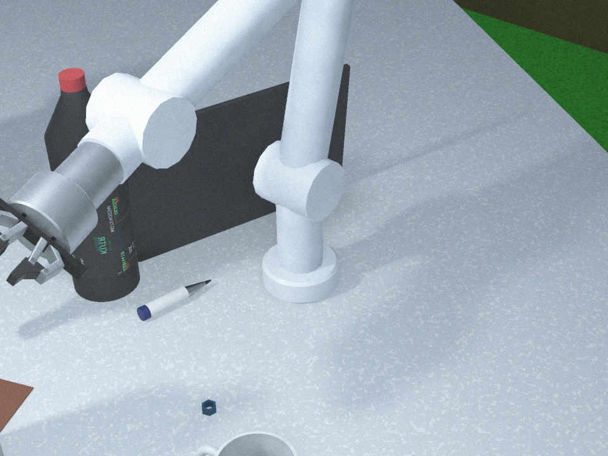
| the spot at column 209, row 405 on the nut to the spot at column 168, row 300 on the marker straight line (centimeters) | 18 |
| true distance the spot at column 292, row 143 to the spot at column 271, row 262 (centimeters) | 19 |
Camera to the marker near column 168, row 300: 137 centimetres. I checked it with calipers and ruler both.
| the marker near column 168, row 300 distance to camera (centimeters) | 137 |
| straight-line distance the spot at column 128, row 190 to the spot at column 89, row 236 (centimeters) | 9 |
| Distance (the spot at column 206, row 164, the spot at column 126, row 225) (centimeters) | 15 |
